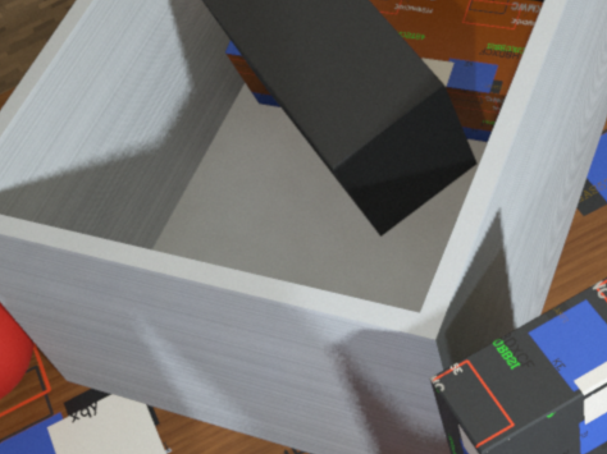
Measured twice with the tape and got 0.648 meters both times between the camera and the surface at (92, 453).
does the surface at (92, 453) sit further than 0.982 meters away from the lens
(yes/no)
no
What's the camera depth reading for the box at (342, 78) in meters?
approx. 0.574 meters
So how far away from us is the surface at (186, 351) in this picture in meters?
approx. 0.56 meters
